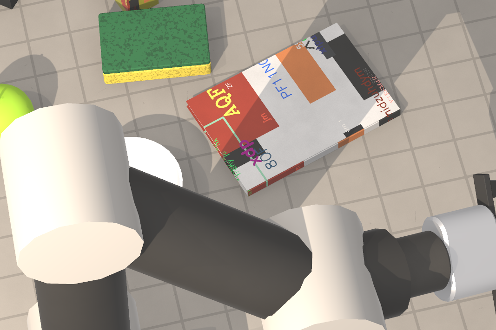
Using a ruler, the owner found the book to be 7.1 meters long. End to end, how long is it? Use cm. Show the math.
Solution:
7.1 meters can't be right, so I'll go by the picture.
Distance from the camera ≈ 249.9 cm
Edge pixels: (216, 149), (369, 67)
Size in the image = √((369 - 216)² + (149 - 67)²) = 174 px
Focal length ≈ 2510 px
Actual size = distance from the camera × size in the image / focal length = 249.9 × 174 / 2510 = 17.3 cm
